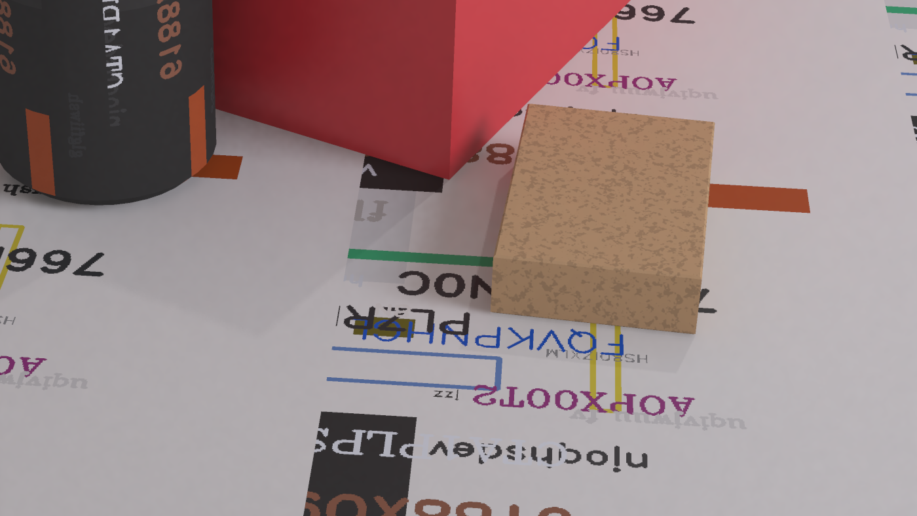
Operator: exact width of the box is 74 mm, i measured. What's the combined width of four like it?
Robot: 296 mm.
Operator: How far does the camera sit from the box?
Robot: About 814 mm.
